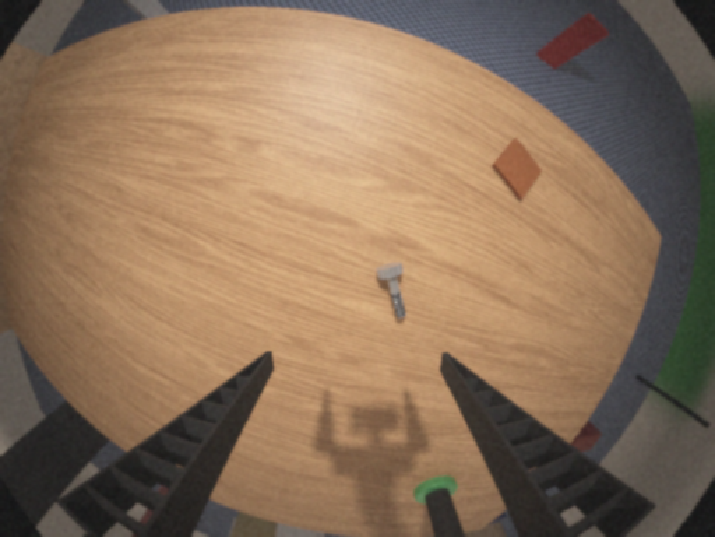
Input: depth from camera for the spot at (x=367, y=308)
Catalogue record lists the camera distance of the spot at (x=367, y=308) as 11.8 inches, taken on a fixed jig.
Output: 11.8 inches
